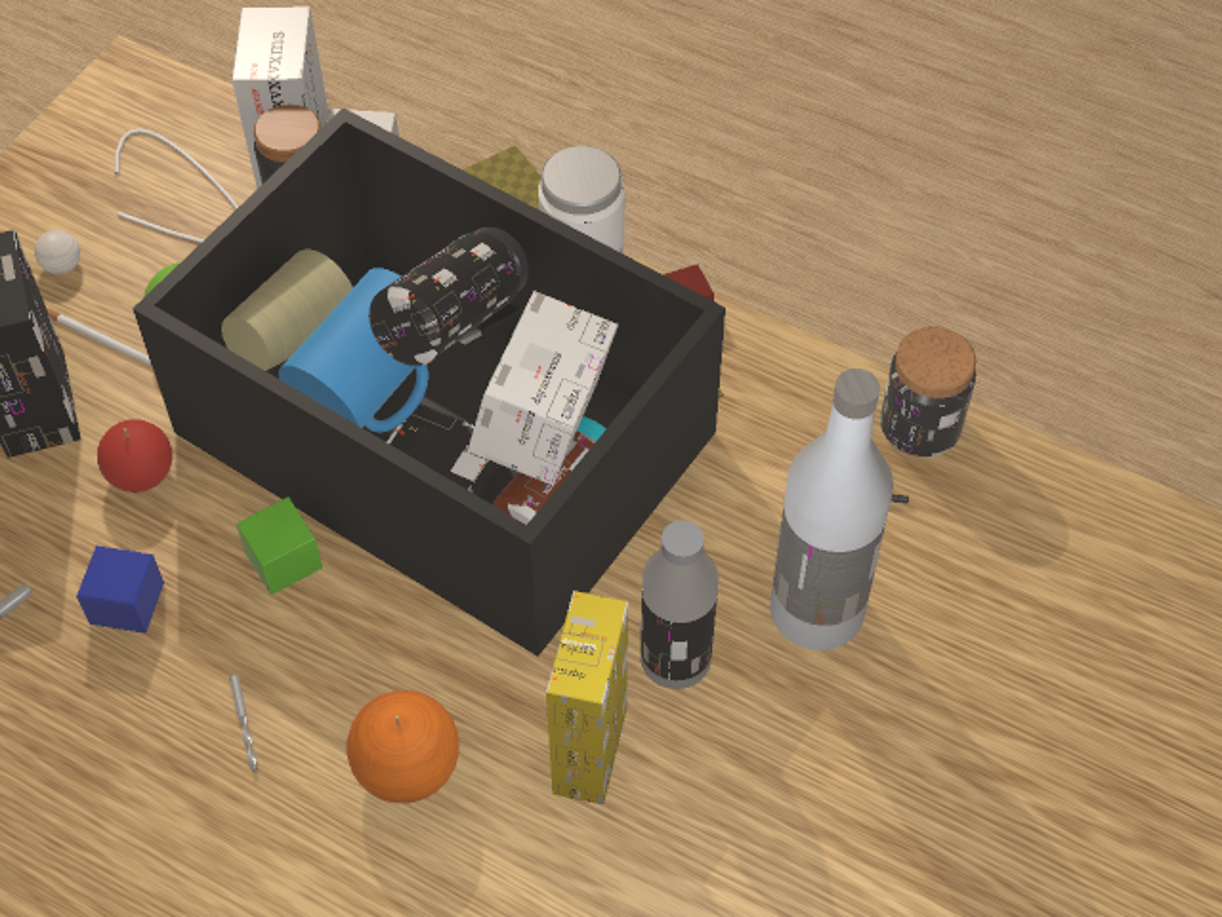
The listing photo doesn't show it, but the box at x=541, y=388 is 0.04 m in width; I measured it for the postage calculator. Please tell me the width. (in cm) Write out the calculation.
Actual size ≈ 4.0 cm (given)
Answer: 4.0 cm
